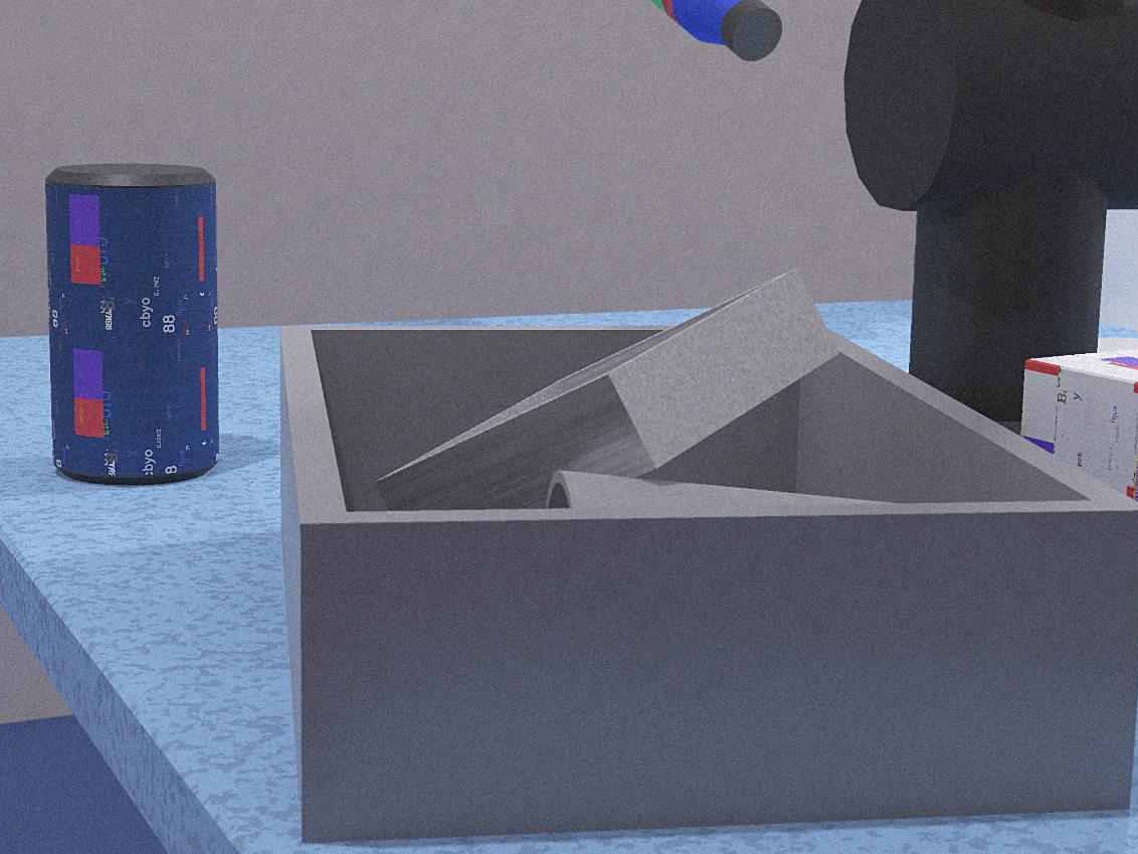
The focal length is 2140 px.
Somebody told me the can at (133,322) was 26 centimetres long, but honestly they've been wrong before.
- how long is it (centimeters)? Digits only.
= 12
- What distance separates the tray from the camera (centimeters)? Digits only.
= 55
